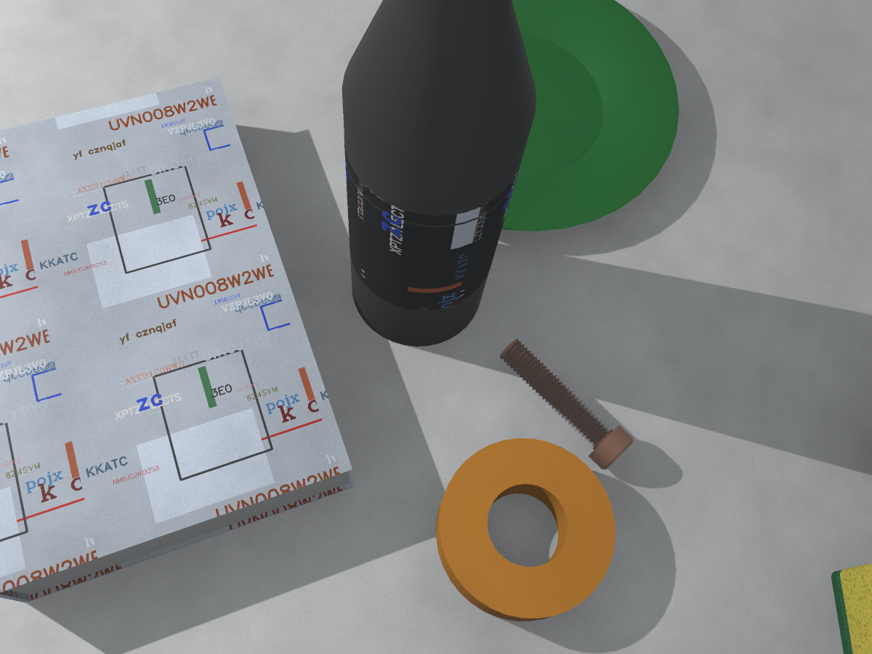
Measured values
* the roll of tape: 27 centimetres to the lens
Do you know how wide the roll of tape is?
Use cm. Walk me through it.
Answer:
Distance ≈ 27.0 cm (as stated)
Opposite edges: (436, 529), (615, 529)
Span in pixels = 615 - 436 = 179 px
Focal length ≈ 830 px
Actual span = distance · span in pixels / focal length = 27.0 · 179 / 830 = 5.8 cm
